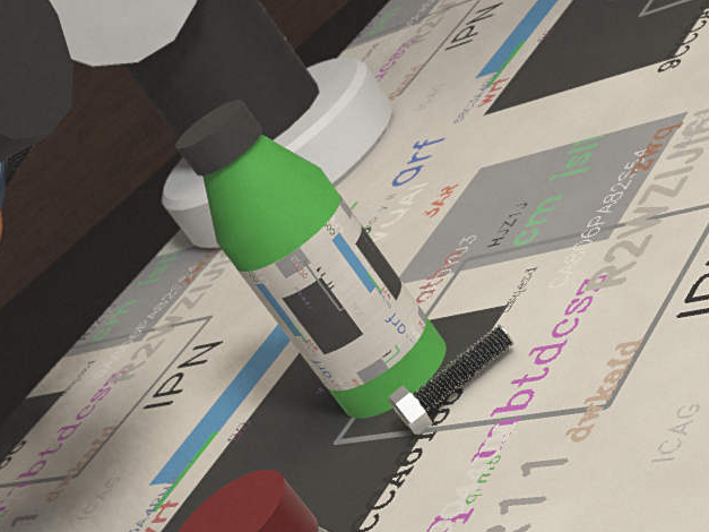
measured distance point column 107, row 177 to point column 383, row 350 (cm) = 349
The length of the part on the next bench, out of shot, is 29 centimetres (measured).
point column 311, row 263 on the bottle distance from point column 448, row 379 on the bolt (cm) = 6.7
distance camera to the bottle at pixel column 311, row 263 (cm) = 60.4
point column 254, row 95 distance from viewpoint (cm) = 88.7
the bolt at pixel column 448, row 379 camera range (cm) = 60
